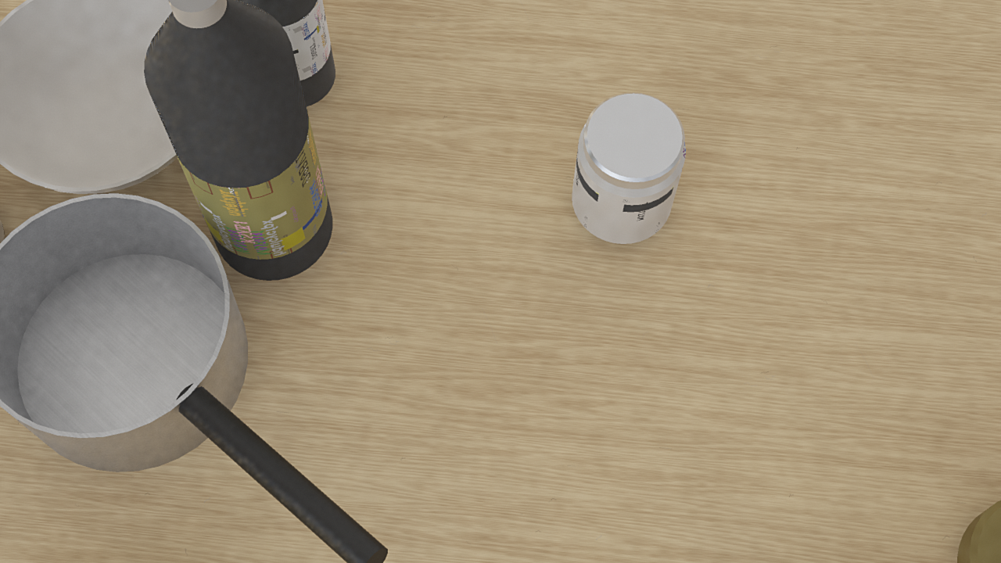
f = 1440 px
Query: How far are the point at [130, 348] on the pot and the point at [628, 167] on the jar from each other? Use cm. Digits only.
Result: 37.4
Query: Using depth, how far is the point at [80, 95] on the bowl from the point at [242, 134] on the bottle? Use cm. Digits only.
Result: 31.2
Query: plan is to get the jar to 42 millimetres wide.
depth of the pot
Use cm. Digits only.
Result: 102.4
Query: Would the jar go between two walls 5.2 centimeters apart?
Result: No
